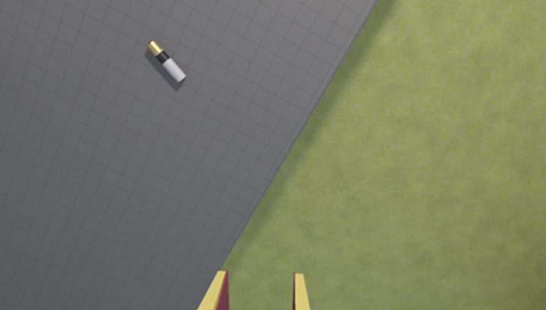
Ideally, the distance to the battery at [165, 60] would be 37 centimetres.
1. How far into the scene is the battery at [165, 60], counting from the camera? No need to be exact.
39 centimetres
